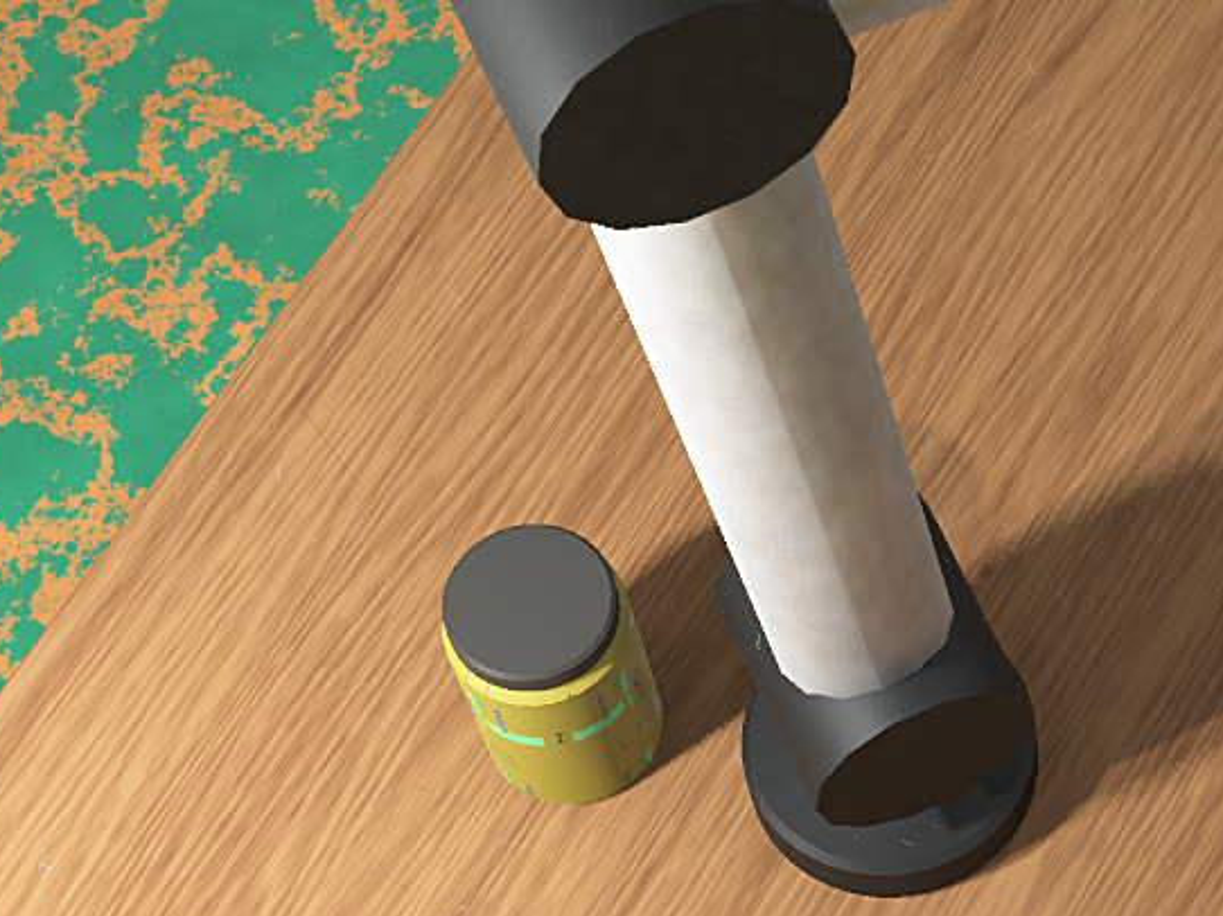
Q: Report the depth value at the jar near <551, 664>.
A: 155 cm.
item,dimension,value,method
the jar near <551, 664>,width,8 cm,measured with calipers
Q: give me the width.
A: 8 cm.
